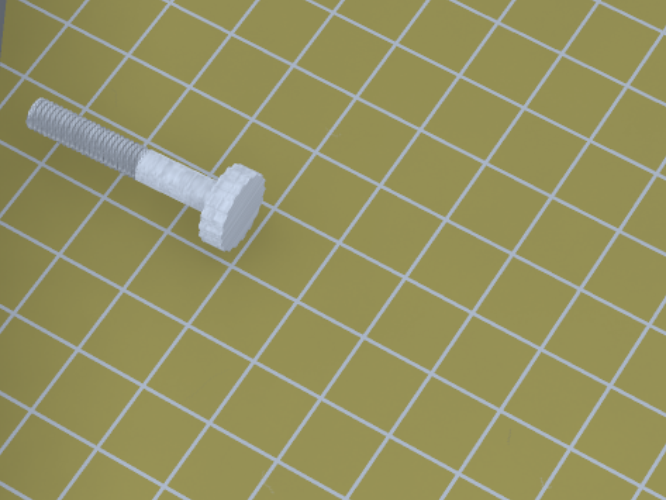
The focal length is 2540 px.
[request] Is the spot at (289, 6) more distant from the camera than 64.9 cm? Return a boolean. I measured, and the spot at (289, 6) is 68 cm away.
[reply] True
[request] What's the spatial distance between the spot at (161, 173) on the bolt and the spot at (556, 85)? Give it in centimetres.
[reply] 10.7 cm.
